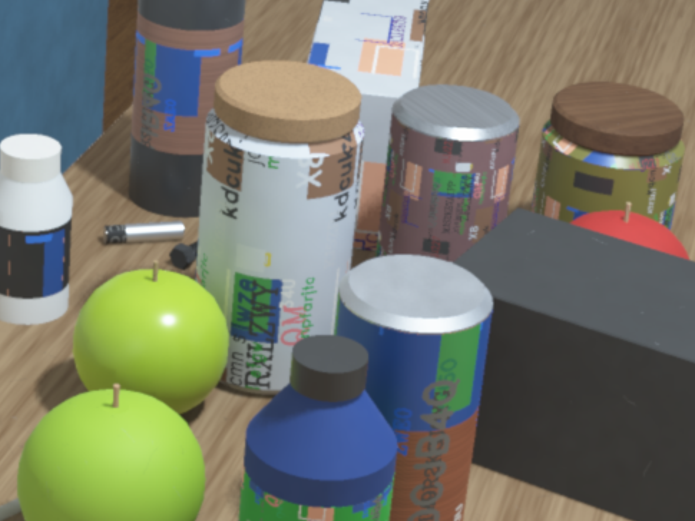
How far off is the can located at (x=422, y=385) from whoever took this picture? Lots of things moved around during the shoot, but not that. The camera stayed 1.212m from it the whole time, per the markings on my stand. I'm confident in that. The depth is 1.212m.
